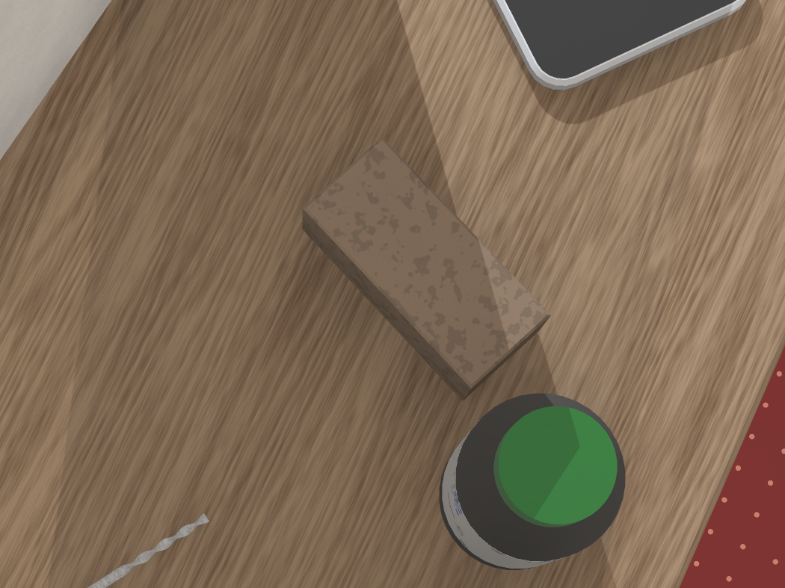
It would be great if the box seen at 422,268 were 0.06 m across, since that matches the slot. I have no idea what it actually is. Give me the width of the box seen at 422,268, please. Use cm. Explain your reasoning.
Depth ≈ 64.3 cm
Edge pixels: (377, 309), (466, 226)
Span in pixels = √((466 − 377)² + (309 − 226)²) = 122 px
Focal length ≈ 2150 px
True span = depth × span in pixels / focal length = 64.3 × 122 / 2150 = 3.6 cm
